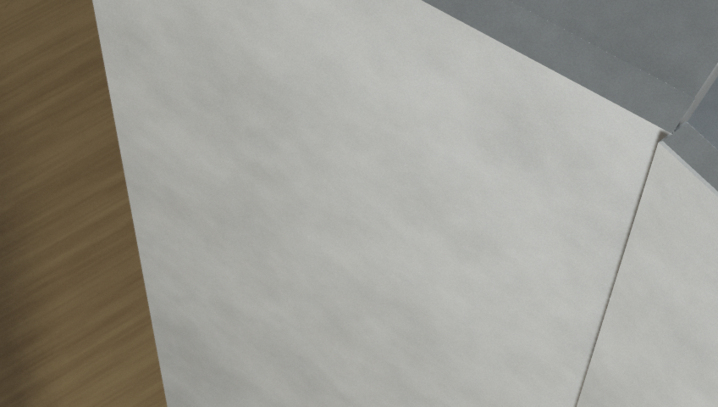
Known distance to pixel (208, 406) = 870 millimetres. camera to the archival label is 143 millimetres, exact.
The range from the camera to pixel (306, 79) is 565 millimetres.
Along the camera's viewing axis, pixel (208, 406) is 870 millimetres out.
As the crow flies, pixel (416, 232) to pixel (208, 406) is 297 millimetres.
